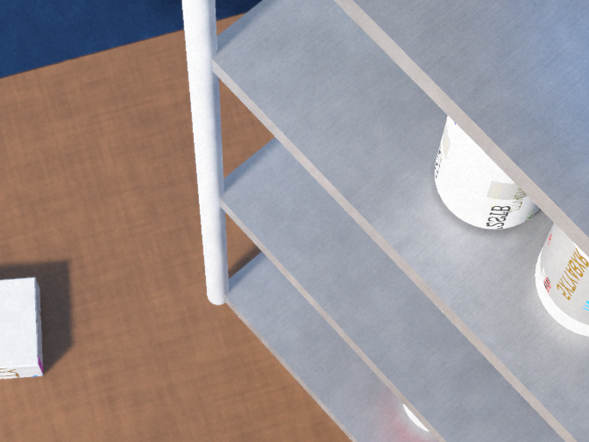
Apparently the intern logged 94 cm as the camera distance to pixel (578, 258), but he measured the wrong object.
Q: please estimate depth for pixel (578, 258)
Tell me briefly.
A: I'd estimate 72 cm.
